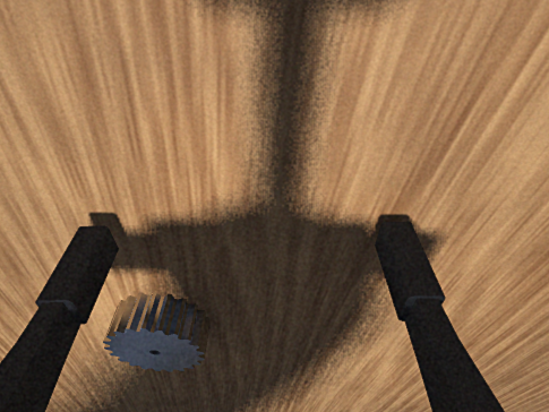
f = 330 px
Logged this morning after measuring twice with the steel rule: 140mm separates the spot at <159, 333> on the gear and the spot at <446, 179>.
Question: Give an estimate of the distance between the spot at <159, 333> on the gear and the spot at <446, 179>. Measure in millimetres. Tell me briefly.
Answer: 140mm, going by the figure you gave.

